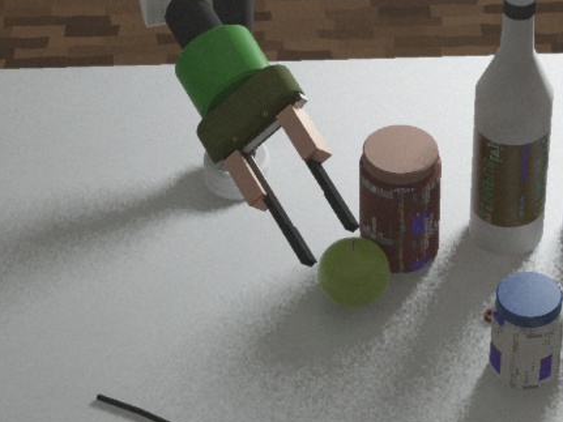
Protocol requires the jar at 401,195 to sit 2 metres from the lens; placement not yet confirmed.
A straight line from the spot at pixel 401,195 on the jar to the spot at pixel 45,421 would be 0.41 metres long.
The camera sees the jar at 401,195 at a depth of 2.15 metres.
